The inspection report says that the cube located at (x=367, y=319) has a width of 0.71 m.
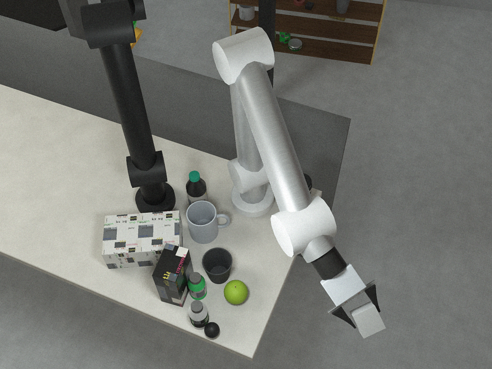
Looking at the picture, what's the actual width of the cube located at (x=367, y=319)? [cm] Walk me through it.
0.71 m can't be right, so I'll go by the picture.
Depth ≈ 112.6 cm
Opposite edges: (356, 325), (378, 314)
Apparent span = √((378 - 356)² + (325 - 314)²) = 25 px
Focal length ≈ 540 px
Physical span = depth × apparent span / focal length = 112.6 × 25 / 540 = 5.2 cm
